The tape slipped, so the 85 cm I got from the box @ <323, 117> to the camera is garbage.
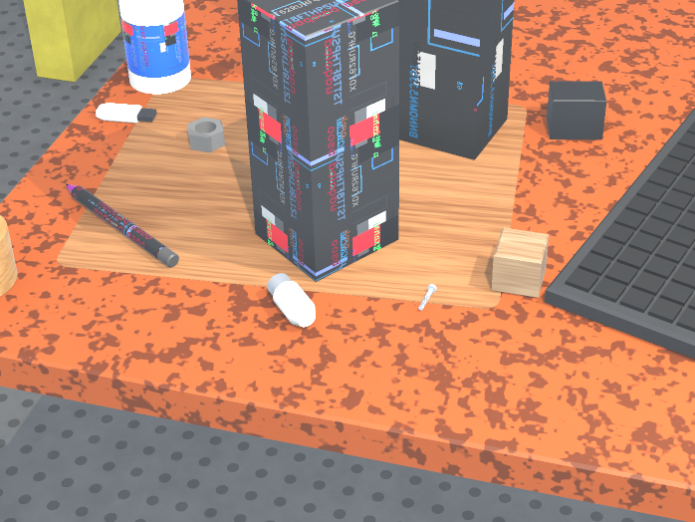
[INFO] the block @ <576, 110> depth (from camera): 98 cm
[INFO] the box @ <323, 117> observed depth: 80 cm
